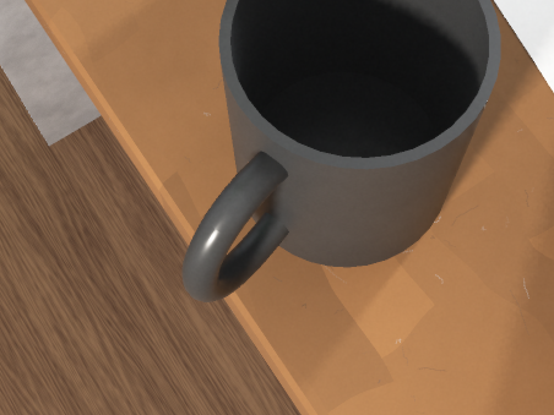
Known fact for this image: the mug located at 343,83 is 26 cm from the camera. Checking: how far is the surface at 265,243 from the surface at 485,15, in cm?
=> about 7 cm
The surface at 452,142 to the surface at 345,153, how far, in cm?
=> about 7 cm
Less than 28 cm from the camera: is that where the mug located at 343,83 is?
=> yep
